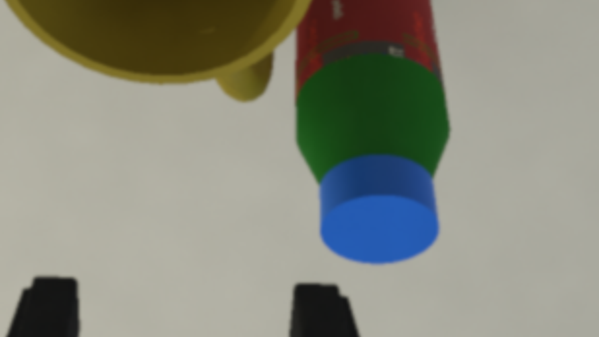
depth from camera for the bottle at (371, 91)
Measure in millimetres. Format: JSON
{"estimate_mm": 238}
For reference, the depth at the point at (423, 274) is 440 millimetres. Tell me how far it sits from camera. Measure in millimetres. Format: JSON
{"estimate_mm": 440}
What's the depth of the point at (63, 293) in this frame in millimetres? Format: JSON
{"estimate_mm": 127}
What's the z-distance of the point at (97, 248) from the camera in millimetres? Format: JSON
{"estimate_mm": 427}
